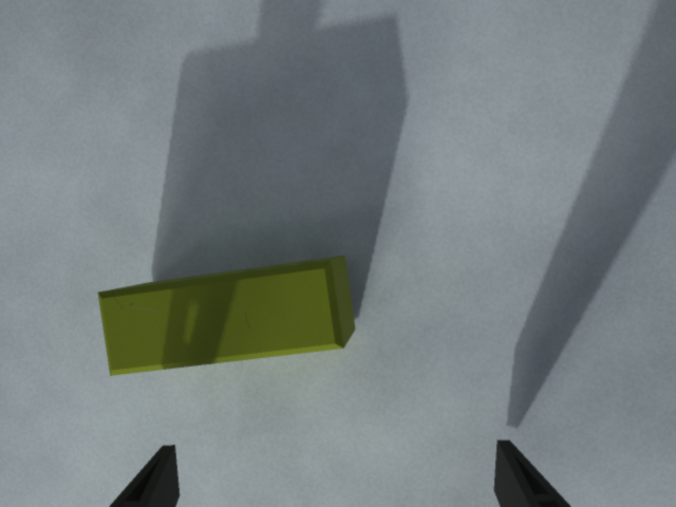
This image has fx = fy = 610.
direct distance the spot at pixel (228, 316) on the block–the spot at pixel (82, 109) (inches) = 2.8
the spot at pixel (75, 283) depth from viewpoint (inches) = 6.1
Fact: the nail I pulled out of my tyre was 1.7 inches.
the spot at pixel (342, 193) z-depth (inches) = 5.7
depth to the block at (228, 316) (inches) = 4.8
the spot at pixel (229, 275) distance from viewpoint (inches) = 4.8
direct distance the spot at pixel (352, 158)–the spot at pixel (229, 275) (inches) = 1.7
